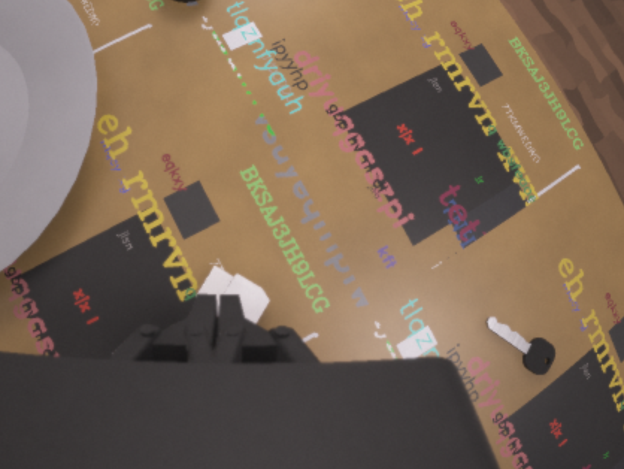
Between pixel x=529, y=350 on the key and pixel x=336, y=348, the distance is 4.2 inches.
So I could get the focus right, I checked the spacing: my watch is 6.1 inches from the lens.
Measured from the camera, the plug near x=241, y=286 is 9.3 inches away.
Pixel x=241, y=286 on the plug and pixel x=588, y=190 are 8.5 inches apart.
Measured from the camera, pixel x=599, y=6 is 50.2 inches away.
